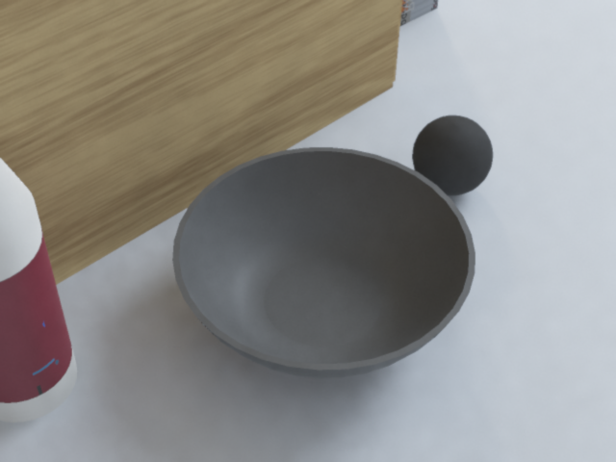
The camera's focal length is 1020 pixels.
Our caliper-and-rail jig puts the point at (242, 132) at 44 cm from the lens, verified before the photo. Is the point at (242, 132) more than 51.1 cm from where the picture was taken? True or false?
false
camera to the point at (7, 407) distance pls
36 cm
